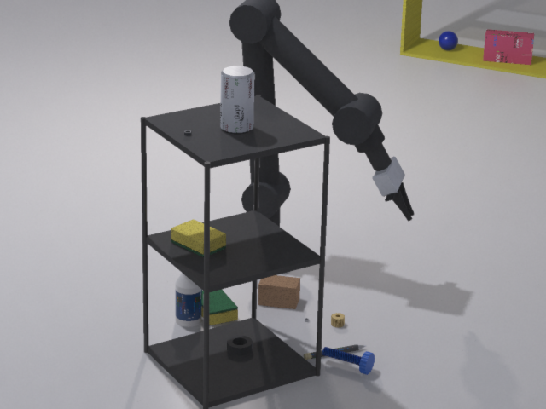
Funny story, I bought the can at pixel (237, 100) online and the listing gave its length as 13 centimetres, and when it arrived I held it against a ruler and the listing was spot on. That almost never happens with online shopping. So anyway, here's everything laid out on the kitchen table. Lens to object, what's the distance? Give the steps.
Physical span = 13.0 cm (from the question)
Opposite edges: (237, 66), (237, 133)
Span in the image = 133 − 66 = 67 px
Focal length ≈ 1530 px
Depth = focal length × physical span / span in the image = 1530 × 13.0 / 67 = 296.9 cm
